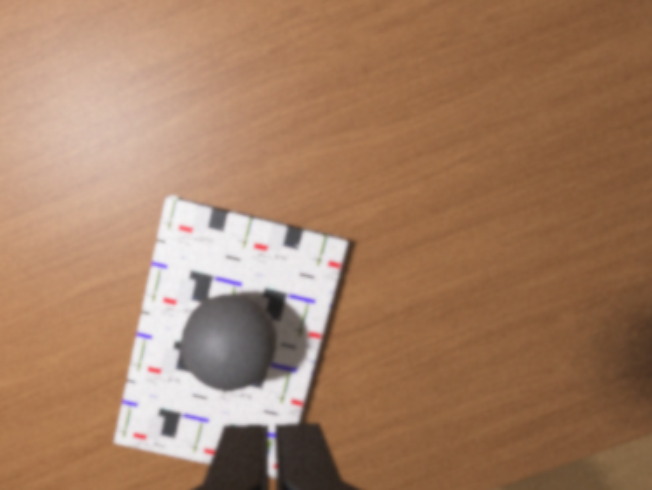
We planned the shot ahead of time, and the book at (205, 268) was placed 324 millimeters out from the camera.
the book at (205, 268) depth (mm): 324
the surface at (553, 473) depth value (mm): 1099
